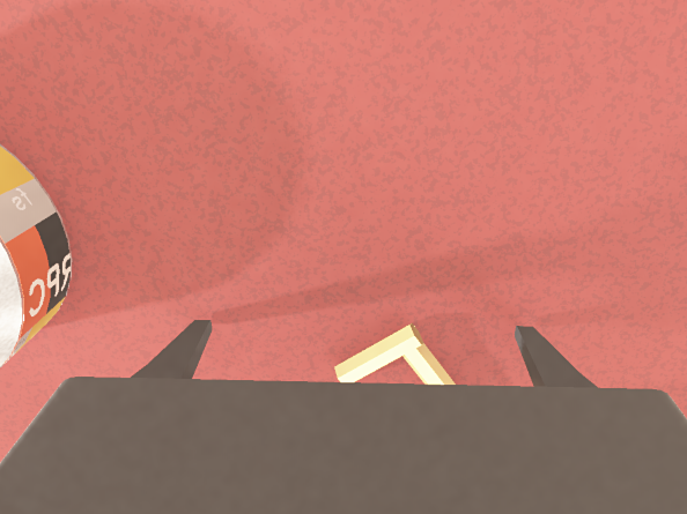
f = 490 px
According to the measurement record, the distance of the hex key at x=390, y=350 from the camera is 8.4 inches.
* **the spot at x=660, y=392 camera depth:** 5.2 inches
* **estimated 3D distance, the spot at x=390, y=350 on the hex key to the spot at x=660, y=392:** 4.1 inches
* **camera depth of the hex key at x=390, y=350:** 8.4 inches
